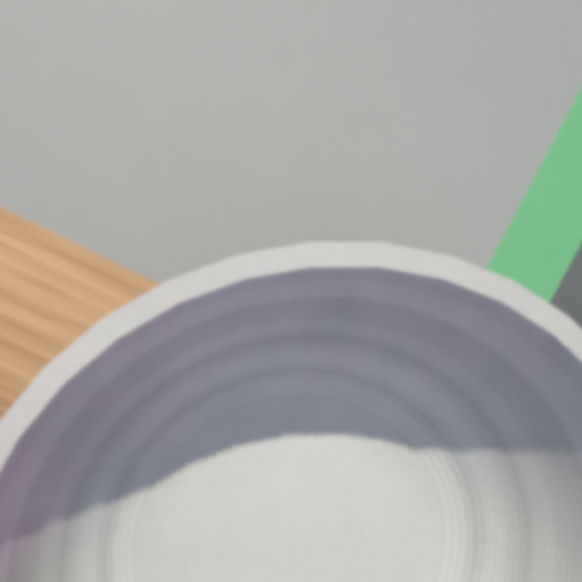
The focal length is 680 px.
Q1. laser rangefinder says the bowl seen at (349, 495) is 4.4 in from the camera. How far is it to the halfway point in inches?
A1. 2.2 in

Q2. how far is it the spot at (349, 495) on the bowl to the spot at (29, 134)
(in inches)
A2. 3 in

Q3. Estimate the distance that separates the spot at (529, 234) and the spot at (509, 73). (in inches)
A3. 1 in

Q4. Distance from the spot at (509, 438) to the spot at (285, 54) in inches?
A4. 2.7 in

